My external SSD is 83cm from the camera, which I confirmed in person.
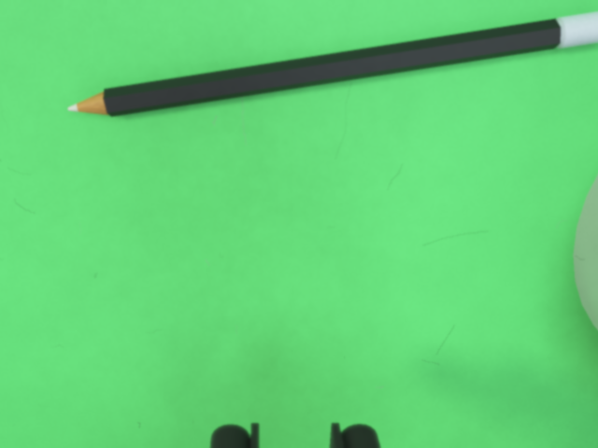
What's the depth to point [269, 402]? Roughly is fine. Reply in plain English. 21cm or so.
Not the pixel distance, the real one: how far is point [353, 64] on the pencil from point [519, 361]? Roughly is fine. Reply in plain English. About 12cm, straight-line.
